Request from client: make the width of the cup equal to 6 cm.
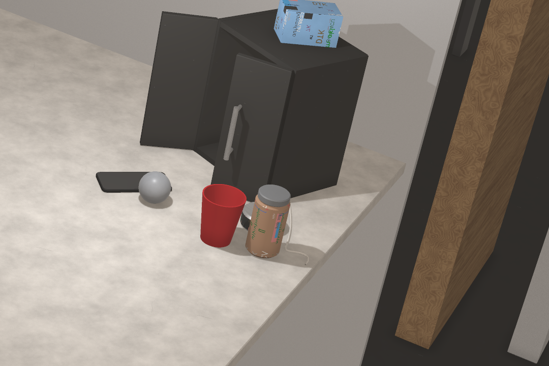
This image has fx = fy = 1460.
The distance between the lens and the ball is 298 cm.
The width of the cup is 8 cm.
